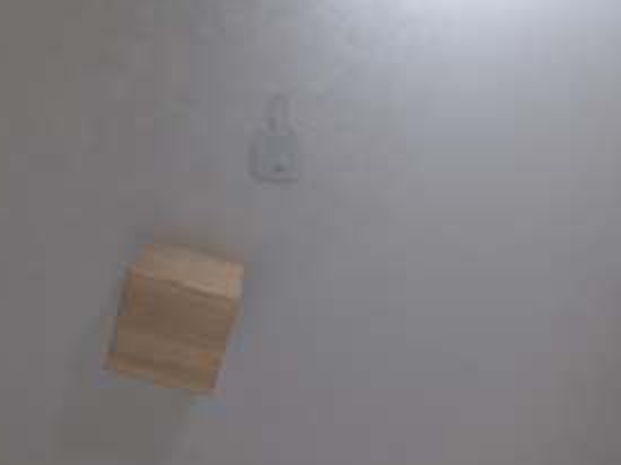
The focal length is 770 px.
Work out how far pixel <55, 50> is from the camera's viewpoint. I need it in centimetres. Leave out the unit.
41.8
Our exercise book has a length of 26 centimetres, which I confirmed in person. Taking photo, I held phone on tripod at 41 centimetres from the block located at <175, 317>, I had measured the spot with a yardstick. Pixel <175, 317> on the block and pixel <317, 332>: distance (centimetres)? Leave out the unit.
10.6
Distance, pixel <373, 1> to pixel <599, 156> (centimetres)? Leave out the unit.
15.9
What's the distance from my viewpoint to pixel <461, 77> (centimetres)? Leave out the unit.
44.9
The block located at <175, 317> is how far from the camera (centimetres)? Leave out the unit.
41
